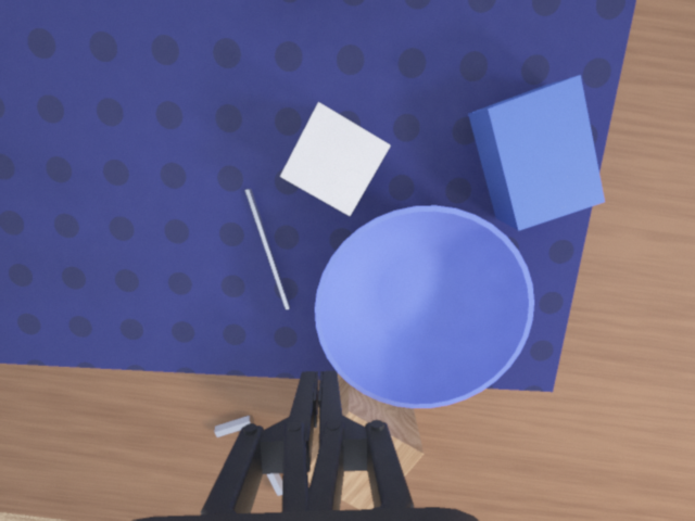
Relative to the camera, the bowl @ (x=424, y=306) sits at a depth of 28.2cm.
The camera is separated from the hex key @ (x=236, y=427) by 30.8cm.
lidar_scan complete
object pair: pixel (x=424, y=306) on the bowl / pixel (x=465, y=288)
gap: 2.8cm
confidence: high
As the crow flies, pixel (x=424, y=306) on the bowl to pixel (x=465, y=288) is 2.8cm.
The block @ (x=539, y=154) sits 20.7cm from the camera.
